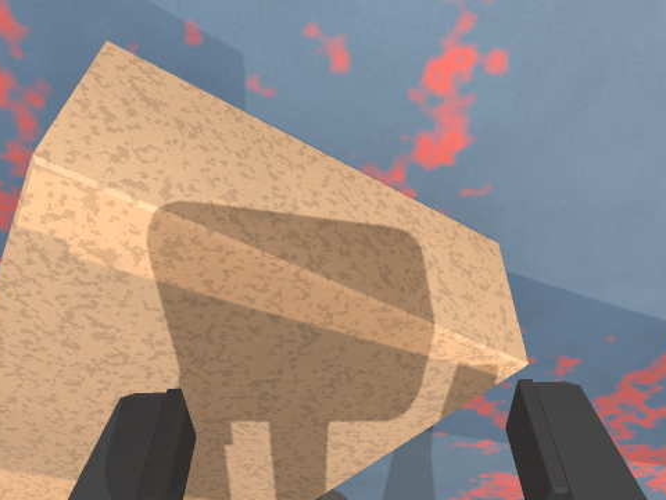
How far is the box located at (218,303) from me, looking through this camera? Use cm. 12 centimetres.
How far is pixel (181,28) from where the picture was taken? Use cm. 12 centimetres.
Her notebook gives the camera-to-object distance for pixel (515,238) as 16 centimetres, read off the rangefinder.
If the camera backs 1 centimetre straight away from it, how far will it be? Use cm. 17 centimetres.
